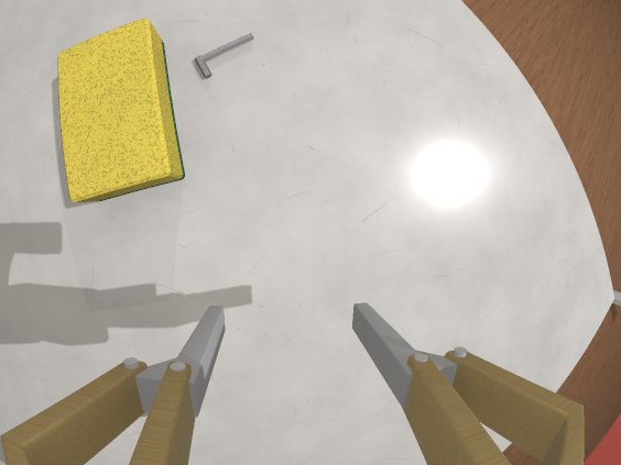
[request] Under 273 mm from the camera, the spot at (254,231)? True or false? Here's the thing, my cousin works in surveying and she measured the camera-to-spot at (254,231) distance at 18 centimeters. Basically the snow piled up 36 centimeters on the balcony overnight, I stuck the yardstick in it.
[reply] True.
